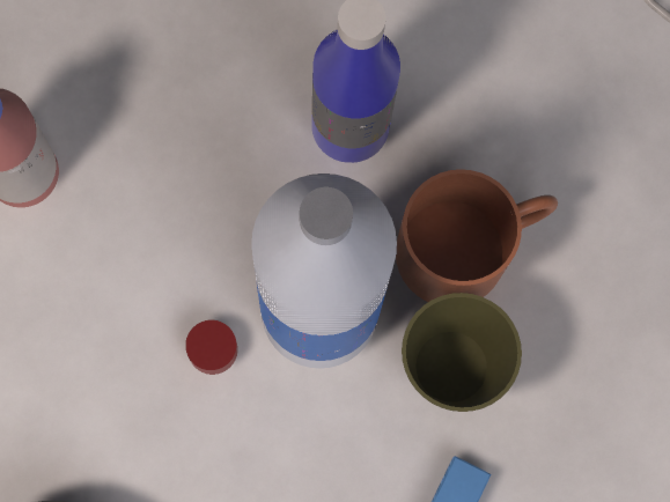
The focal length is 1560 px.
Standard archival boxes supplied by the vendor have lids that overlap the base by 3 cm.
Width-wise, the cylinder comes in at 3.7 cm.
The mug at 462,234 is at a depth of 117.7 cm.
